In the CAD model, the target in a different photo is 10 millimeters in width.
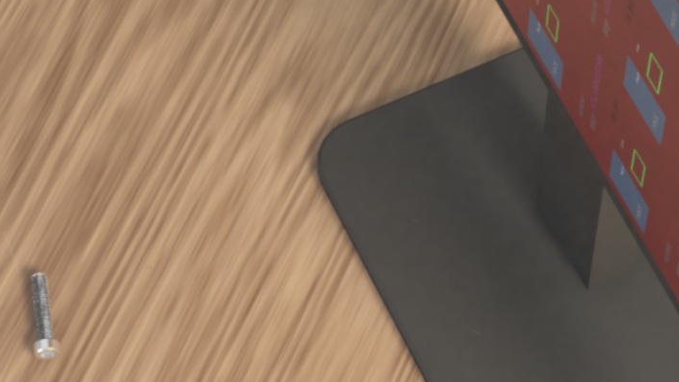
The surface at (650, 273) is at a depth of 1322 millimeters.
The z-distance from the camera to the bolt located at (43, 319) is 1316 millimeters.
